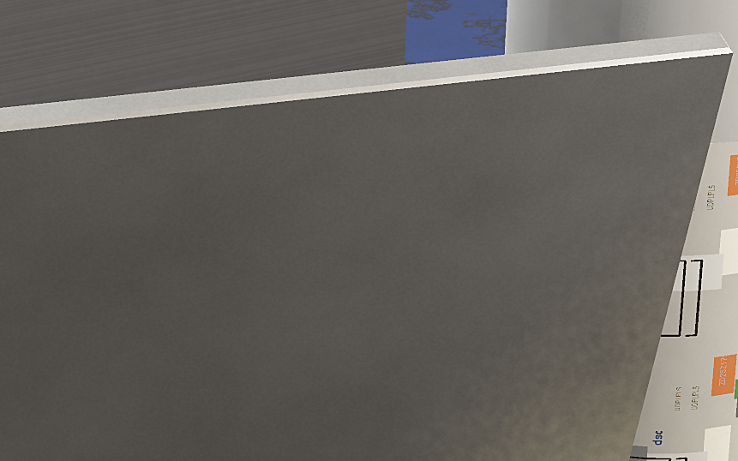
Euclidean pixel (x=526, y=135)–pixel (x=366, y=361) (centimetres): 7
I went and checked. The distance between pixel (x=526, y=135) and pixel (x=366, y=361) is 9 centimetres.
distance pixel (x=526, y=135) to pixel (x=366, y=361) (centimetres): 9
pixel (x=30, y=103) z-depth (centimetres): 211
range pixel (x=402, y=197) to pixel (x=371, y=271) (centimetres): 3
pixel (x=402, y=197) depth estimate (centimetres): 117
